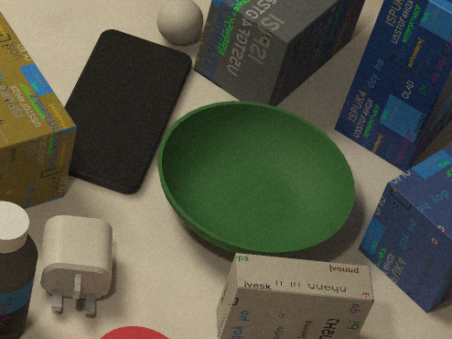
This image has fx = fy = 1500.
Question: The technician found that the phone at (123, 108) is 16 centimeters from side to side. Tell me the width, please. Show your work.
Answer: Physical size ≈ 16.0 cm (as stated)
Answer: 16.0 cm
